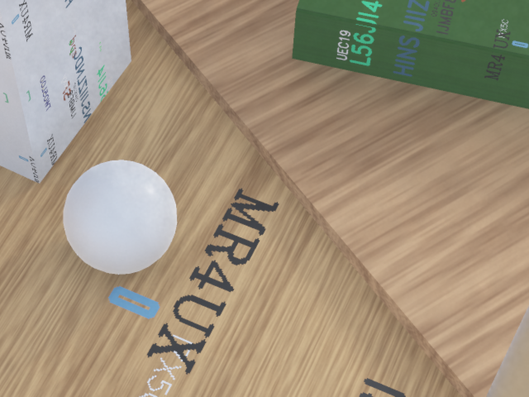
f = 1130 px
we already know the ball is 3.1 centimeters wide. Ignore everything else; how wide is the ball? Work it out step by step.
Physical size = 3.1 cm (your figure)
No estimate is needed, so the answer is 3.1 cm.
